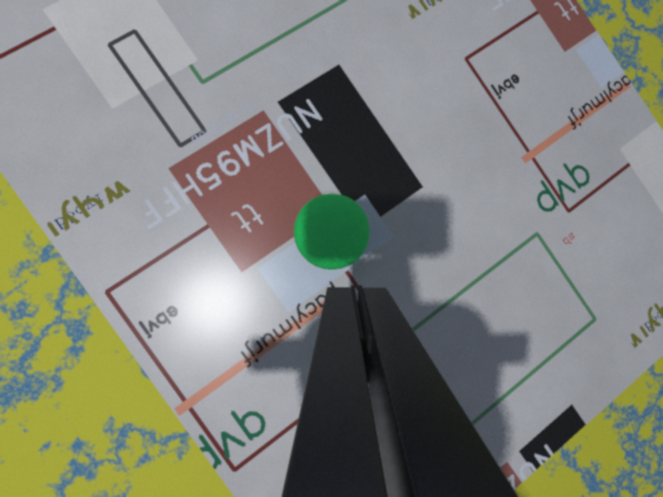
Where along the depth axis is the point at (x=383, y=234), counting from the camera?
The depth is 8.6 inches.
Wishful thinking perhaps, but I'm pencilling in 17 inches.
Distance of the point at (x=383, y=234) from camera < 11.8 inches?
Yes.
